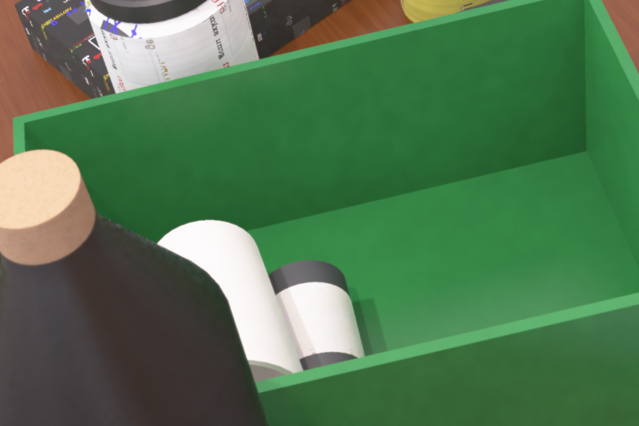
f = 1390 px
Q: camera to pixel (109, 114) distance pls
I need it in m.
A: 0.704 metres
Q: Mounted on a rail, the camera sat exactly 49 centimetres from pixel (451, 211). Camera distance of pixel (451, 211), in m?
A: 0.49 metres
